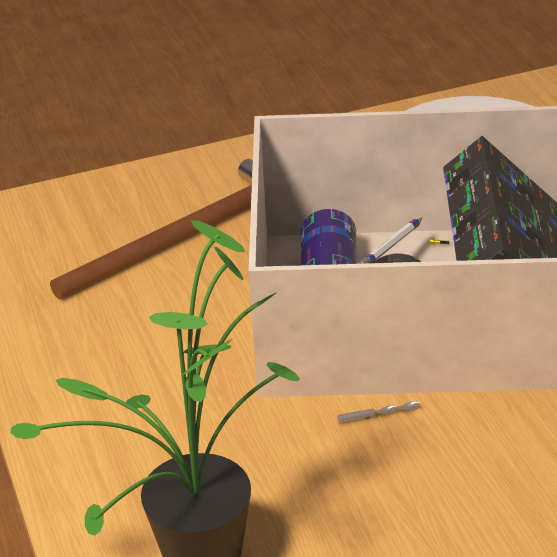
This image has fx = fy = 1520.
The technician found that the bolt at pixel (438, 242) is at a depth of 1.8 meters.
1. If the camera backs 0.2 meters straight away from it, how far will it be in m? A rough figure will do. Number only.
2
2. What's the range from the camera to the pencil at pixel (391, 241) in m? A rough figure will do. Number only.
1.7
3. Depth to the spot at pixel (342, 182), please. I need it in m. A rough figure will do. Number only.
1.8
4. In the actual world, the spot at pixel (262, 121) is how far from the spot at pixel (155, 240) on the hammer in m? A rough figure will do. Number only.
0.2
